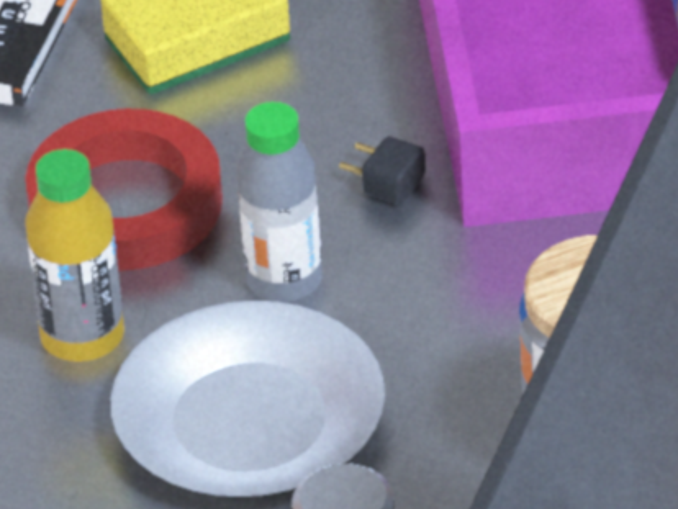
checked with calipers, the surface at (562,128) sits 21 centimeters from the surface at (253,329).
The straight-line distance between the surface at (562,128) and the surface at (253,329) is 21 centimeters.
